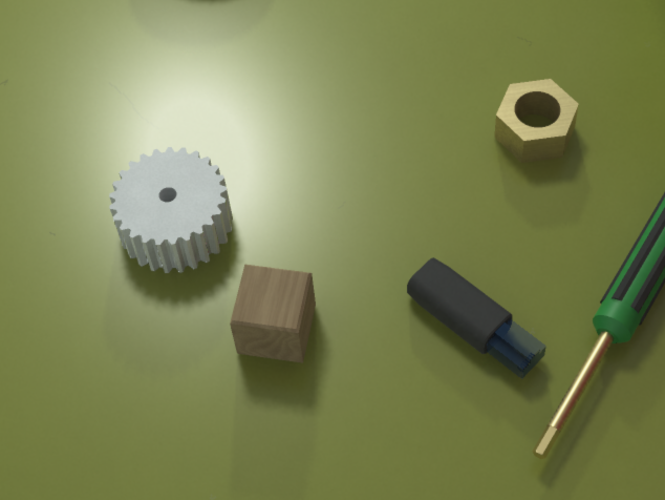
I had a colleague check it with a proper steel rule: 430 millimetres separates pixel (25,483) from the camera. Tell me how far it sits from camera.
430 millimetres
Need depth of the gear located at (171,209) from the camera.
Approx. 460 millimetres
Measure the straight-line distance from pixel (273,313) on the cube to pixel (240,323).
Approx. 11 millimetres
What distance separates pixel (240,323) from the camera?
Approx. 431 millimetres
